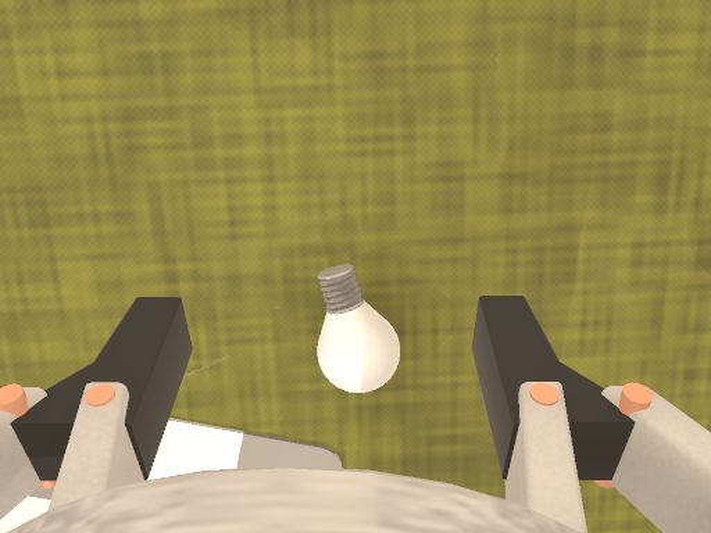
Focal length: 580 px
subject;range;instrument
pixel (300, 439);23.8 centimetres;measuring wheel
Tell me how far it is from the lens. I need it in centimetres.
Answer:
23.8
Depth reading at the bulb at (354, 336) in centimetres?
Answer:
20
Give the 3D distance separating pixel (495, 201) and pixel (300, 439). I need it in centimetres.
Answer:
12.3
